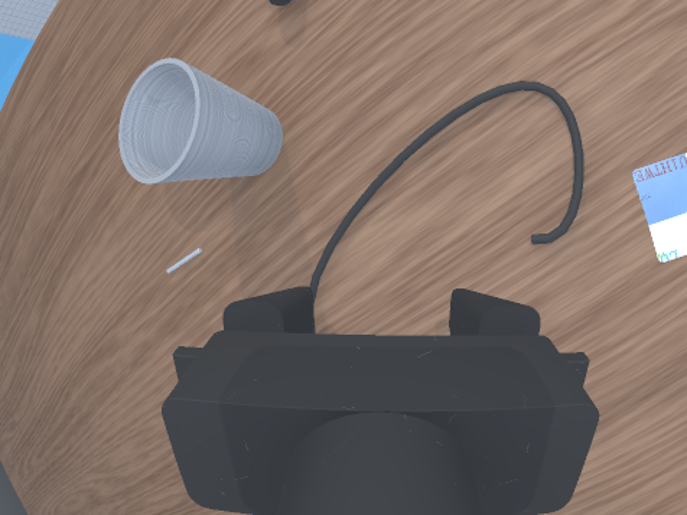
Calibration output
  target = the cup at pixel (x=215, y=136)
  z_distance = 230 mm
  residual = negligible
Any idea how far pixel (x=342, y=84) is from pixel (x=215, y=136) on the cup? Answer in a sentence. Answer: It comes to 95 mm.
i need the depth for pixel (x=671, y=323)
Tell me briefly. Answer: 199 mm.
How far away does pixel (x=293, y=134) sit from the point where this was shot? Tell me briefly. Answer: 296 mm.
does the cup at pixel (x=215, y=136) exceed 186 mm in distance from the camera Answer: yes
